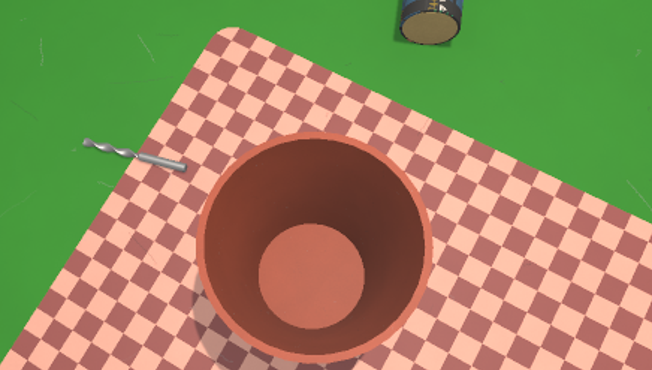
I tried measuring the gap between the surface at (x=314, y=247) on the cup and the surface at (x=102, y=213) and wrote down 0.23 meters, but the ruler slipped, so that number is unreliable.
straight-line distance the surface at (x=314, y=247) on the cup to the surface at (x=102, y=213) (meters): 0.123
